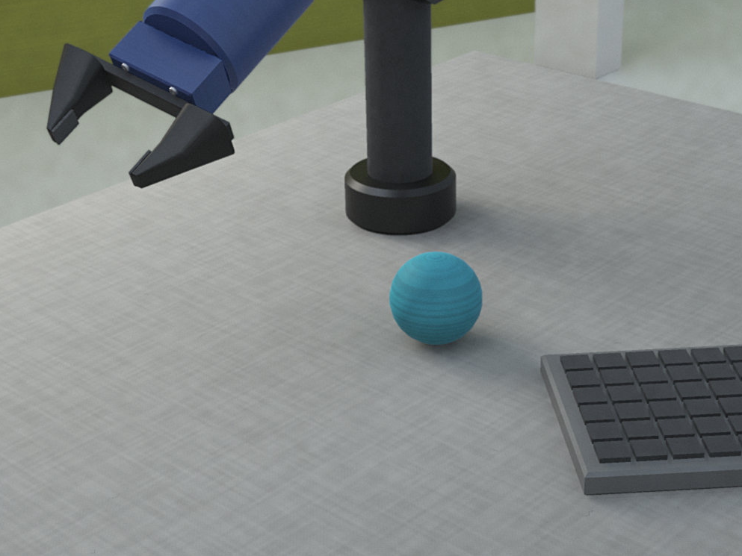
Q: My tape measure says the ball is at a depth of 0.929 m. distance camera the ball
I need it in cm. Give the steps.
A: Distance = 92.9 cm (given)
No estimate is needed, so the answer is 92.9 cm.
